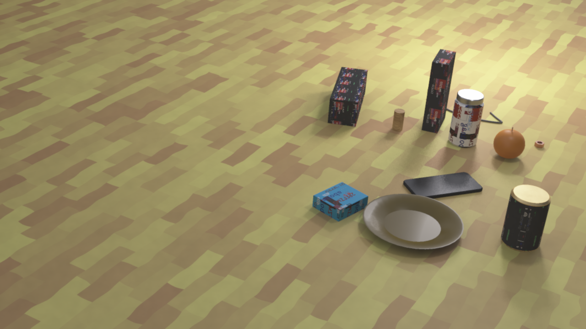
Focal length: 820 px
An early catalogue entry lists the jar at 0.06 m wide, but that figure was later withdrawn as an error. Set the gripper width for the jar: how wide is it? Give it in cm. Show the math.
Distance: about 189.4 cm
Edges: (452, 116), (480, 120)
Span in the image = sqrt((480 - 452)^2 + (120 - 116)^2) = 28 px
True span = distance * span in the image / focal length = 189.4 * 28 / 820 = 6.5 cm
